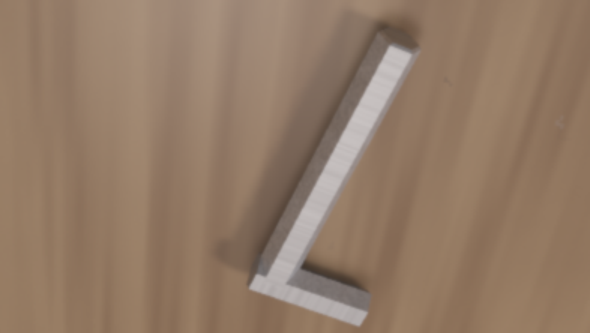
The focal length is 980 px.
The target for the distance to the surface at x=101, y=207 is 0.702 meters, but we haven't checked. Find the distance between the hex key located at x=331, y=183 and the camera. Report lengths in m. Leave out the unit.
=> 0.175
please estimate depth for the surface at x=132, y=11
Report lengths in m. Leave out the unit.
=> 0.165
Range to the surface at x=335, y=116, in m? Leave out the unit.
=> 0.171
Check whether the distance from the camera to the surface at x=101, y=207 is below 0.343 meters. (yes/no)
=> Yes
